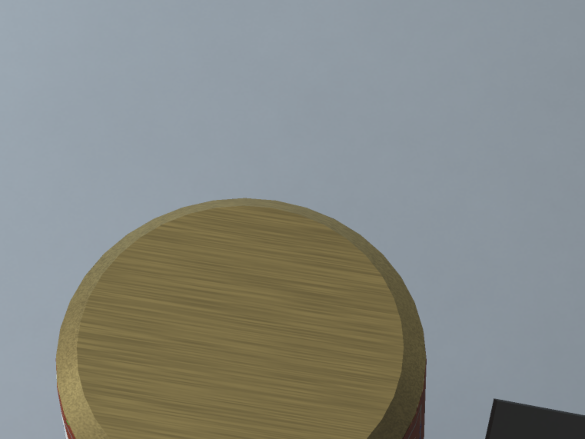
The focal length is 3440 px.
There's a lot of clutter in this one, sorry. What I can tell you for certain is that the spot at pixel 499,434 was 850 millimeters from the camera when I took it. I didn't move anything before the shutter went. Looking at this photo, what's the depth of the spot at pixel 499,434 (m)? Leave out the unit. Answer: 0.85
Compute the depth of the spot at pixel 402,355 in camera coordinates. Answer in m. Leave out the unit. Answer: 0.818
